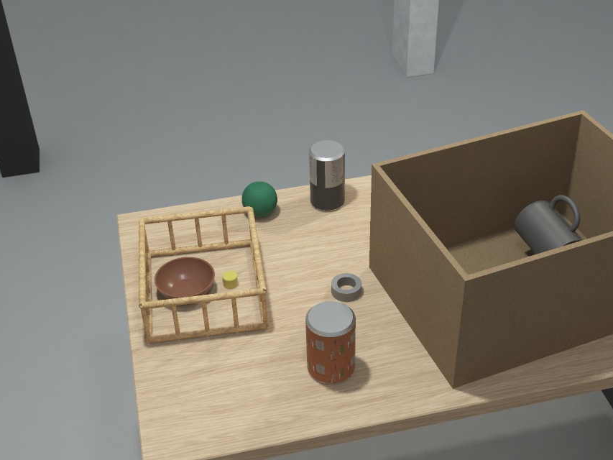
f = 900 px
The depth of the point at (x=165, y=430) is 4.3 ft.
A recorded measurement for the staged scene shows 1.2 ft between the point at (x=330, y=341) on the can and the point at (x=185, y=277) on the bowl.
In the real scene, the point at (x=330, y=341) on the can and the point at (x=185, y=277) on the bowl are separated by 1.2 ft, point to point.
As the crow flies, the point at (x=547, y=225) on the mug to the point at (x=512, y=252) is 0.4 ft.
